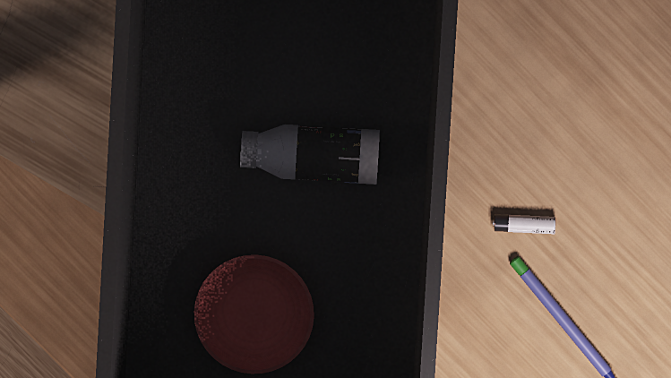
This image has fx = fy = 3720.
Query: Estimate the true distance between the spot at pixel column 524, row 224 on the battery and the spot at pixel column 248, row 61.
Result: 0.26 m
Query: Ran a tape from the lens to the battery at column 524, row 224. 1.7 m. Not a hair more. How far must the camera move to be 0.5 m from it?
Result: 1.2 m
